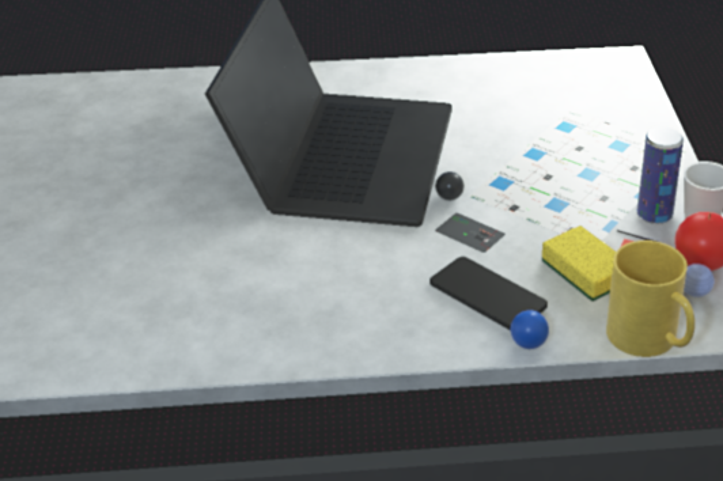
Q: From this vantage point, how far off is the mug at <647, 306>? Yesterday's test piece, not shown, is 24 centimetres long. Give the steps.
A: True size ≈ 14.1 cm
Edge pixels: (650, 241), (650, 356)
Apparent size = 356 − 241 = 115 px
Focal length ≈ 1190 px
Depth = focal length × true size / apparent size = 1190 × 14.1 / 115 = 145.9 cm
